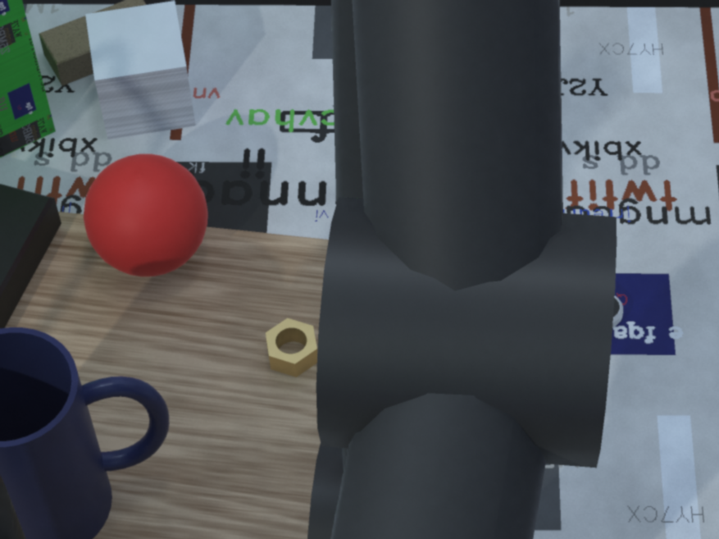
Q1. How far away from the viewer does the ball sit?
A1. About 96.2 centimetres.

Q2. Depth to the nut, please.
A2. About 98.4 centimetres.

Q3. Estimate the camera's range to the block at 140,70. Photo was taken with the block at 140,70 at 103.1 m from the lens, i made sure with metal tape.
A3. 103.1 m can't be right. It looks like about 103.1 centimetres.

